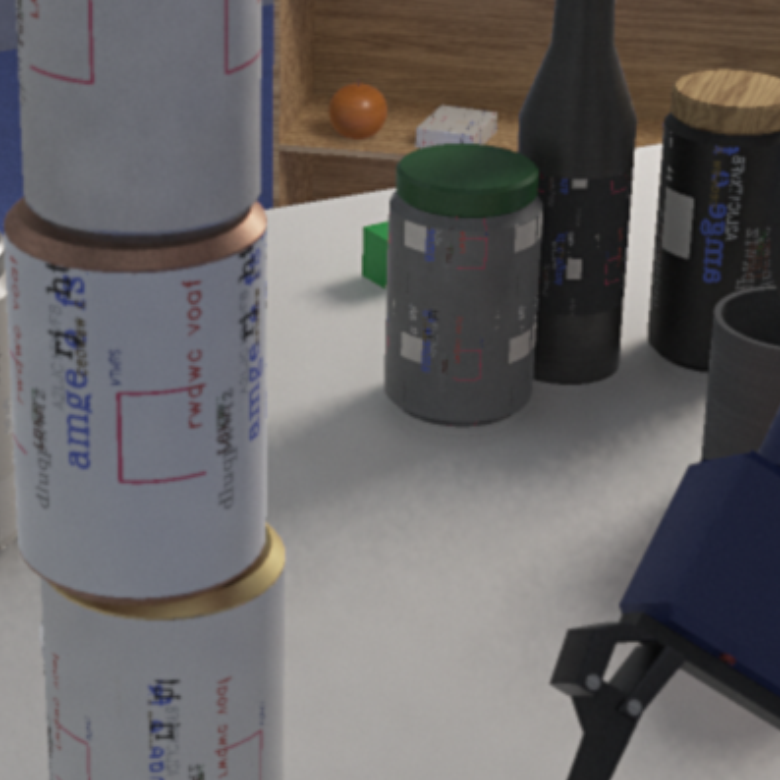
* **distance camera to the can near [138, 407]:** 62.8 centimeters
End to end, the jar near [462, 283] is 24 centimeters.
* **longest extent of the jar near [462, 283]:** 24 centimeters
